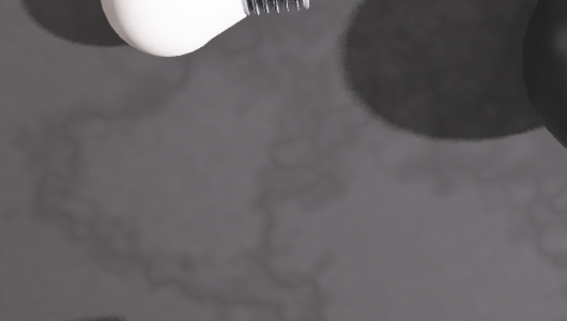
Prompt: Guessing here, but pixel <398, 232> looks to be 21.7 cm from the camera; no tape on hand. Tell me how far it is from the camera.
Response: ~16.2 cm.

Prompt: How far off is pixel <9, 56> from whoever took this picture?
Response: ~14.6 cm.

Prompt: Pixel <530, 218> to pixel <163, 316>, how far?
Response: ~9.5 cm.

